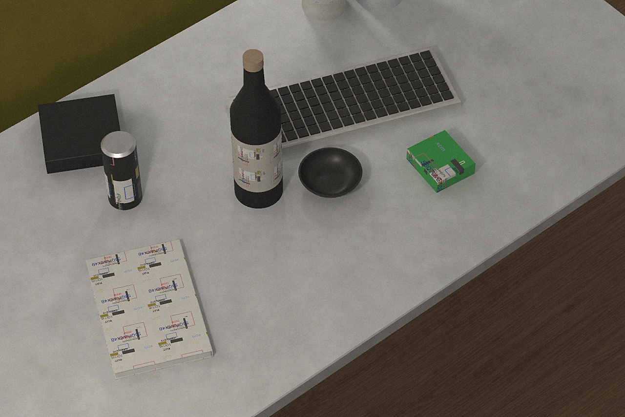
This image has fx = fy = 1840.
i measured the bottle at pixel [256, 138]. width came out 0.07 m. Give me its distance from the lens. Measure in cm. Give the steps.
Physical span ≈ 7.0 cm (as stated)
Opposite edges: (231, 129), (280, 127)
Span in the image = √((280 - 231)² + (129 - 127)²) = 49 px
Distance from the camera = focal length · physical span / span in the image = 1840 · 7.0 / 49 = 262.9 cm
